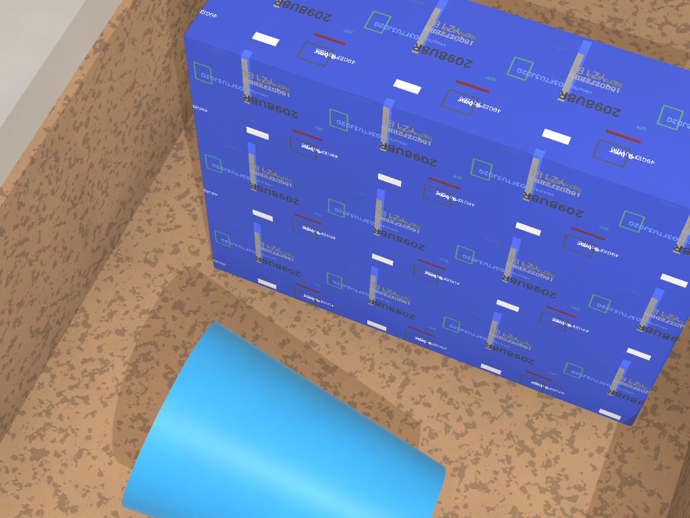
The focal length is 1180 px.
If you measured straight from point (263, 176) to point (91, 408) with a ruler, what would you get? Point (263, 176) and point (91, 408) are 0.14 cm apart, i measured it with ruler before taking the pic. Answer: I think there's been a mix-up: it looks like 0.145 m, not 0.14 cm.
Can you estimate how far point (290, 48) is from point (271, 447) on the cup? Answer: 0.149 m
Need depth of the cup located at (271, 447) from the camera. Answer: It's about 0.444 m away.
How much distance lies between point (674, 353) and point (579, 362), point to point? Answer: 0.073 m or so.
